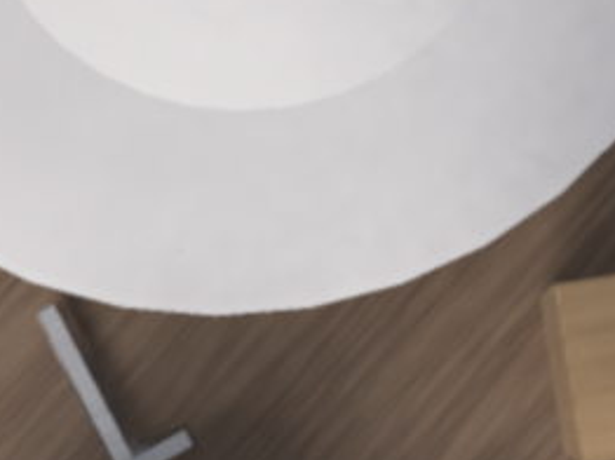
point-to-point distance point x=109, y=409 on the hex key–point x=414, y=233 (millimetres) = 77
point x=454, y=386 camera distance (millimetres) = 217
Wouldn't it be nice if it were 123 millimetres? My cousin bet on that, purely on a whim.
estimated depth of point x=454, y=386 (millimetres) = 217
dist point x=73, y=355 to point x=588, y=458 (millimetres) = 114
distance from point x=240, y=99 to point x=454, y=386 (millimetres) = 82
